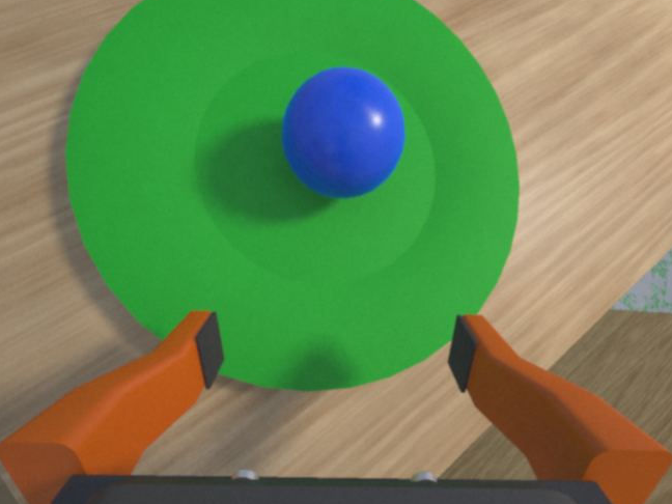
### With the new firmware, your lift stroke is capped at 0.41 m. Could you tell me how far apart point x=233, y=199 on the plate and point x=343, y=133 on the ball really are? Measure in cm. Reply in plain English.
Estimated: 7.2 cm.

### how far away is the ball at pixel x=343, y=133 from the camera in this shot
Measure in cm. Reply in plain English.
It's 11.1 cm away.

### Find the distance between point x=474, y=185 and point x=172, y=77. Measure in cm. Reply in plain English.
Close to 17.4 cm.

